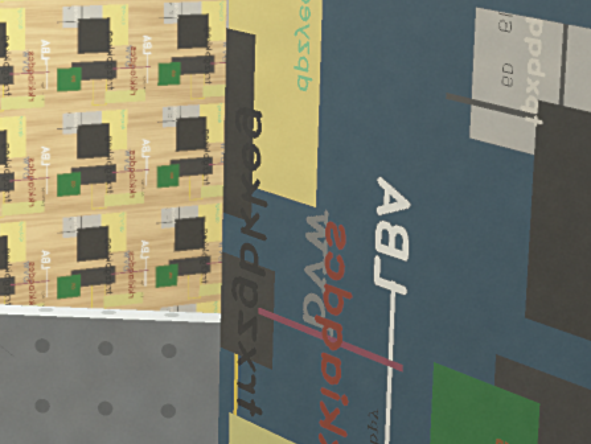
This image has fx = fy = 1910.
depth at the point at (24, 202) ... 286 centimeters
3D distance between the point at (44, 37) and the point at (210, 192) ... 37.3 centimeters
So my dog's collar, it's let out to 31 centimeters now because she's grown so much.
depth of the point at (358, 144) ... 36.6 centimeters
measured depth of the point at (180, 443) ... 127.3 centimeters
